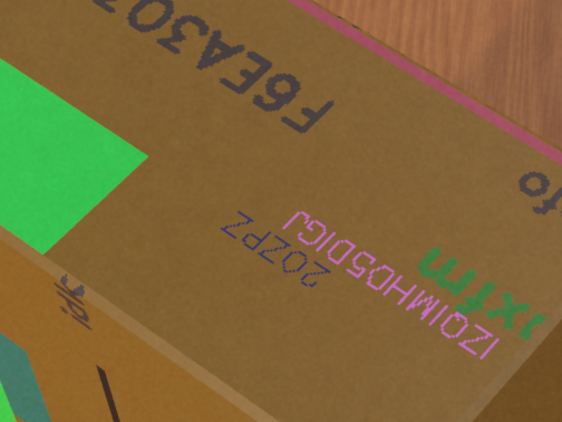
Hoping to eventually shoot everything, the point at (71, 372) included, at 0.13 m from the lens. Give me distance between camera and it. 0.18 m
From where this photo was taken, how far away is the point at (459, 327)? 0.15 m
